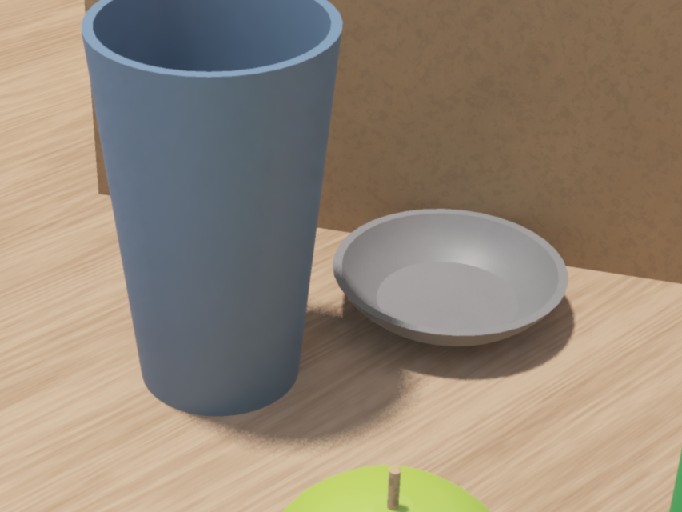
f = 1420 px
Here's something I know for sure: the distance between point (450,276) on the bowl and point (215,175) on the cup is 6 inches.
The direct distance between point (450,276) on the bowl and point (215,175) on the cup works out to 6 inches.
